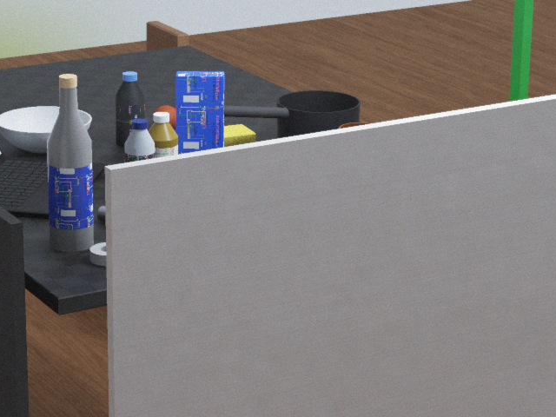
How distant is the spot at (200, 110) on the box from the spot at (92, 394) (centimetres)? 141 cm
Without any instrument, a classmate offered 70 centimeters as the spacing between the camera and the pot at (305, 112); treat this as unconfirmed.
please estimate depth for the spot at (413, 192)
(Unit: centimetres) 296 cm
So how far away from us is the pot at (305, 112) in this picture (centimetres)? 364 cm
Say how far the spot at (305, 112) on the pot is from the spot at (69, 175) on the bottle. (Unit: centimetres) 70 cm
